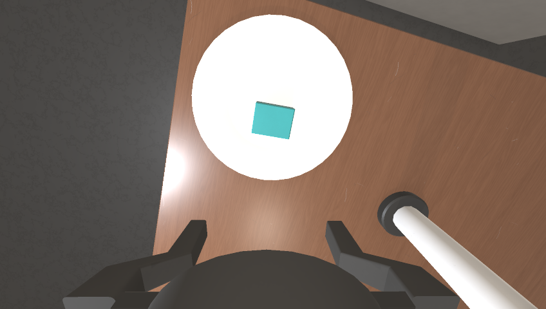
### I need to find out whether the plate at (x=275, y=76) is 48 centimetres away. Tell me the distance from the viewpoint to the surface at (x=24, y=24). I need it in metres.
0.963

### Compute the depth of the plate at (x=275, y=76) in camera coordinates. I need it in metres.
0.348

